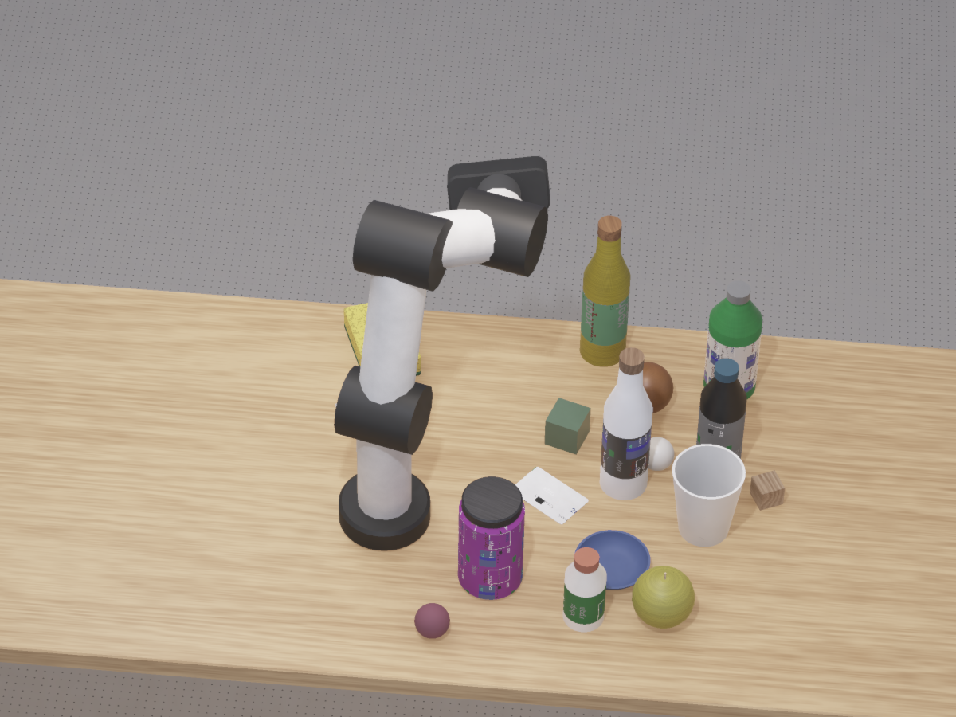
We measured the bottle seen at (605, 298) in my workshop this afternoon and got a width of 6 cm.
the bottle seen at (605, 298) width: 6 cm
